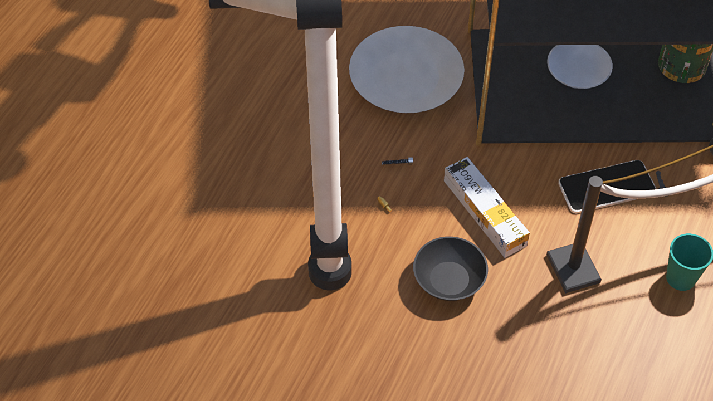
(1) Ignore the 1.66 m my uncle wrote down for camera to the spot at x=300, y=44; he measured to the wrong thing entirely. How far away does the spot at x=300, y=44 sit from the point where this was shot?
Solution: The spot at x=300, y=44 sits about 2.29 m away.
